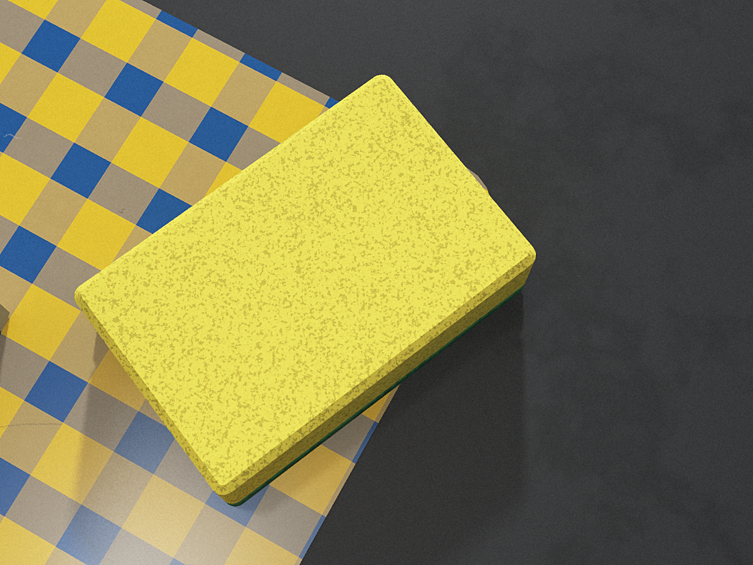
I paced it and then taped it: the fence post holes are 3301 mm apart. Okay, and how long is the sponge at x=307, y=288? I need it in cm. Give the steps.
Depth ≈ 31.1 cm
Opposite edges: (149, 403), (467, 170)
Span in pixels = sqrt((467 - 149)^2 + (403 - 170)^2) = 394 px
Focal length ≈ 1280 px
Physical span = depth * span in pixels / focal length = 31.1 * 394 / 1280 = 9.6 cm
